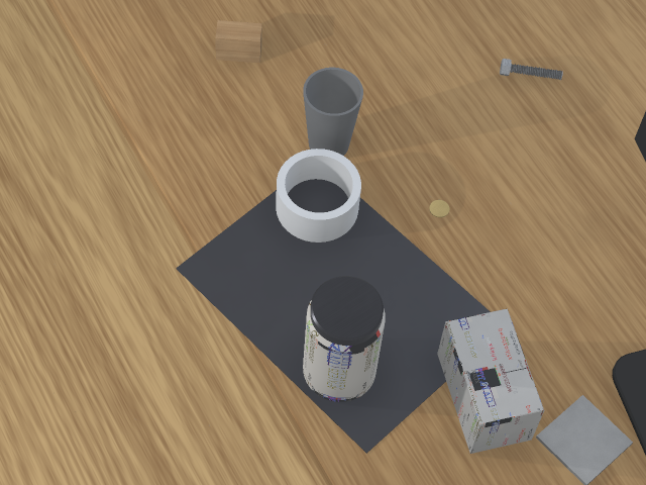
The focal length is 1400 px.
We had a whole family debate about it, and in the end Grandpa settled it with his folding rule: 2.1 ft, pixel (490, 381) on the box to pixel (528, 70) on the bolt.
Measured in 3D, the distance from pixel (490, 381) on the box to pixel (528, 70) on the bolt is 2.1 ft.
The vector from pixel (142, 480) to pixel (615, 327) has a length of 4.1 ft.
